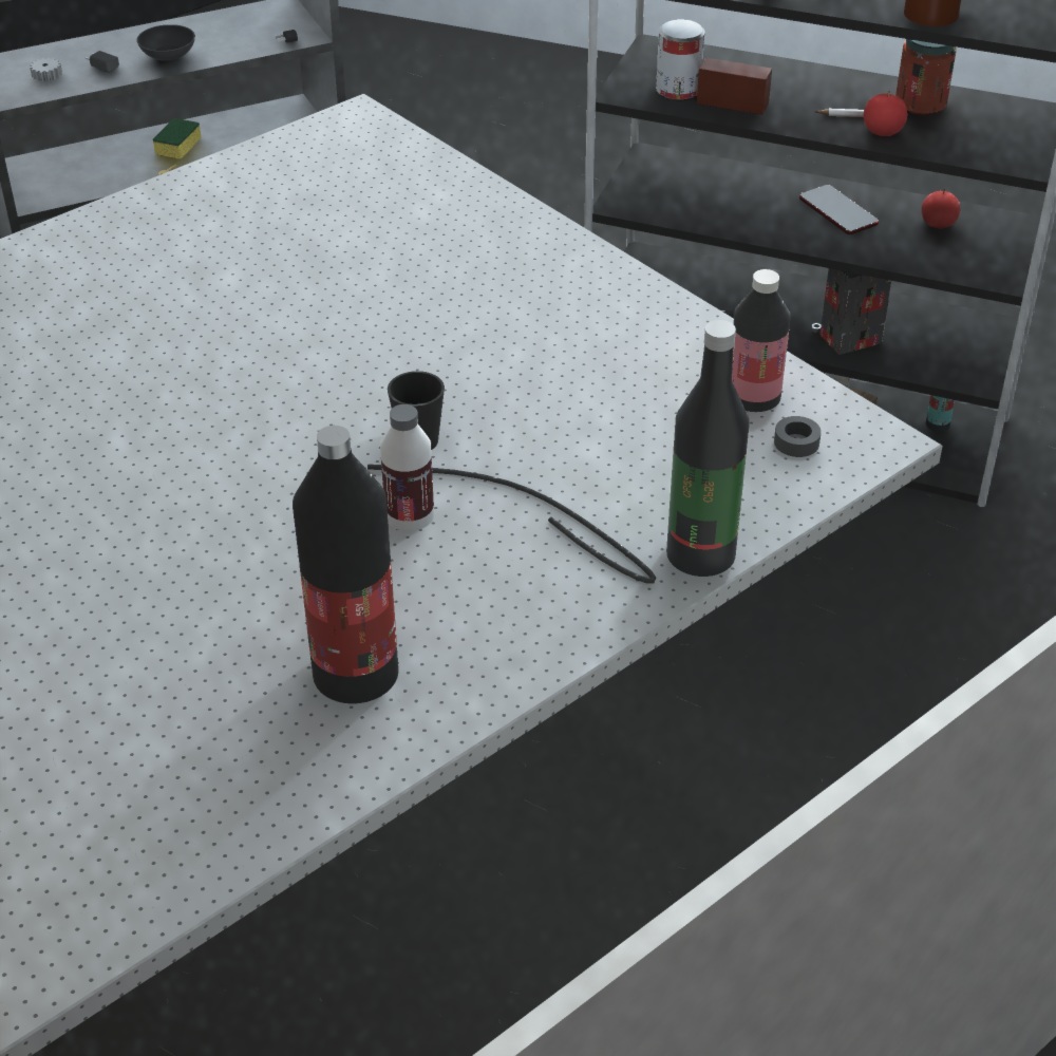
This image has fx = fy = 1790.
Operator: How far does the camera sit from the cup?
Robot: Approximately 6.9 ft.
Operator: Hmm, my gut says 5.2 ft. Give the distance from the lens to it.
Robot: Approximately 6.9 ft.
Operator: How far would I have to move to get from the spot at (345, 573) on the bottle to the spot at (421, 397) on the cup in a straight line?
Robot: Approximately 1.5 ft.
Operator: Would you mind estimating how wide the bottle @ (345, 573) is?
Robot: Approximately 0.3 ft.
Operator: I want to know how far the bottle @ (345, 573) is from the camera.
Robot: Approximately 5.5 ft.
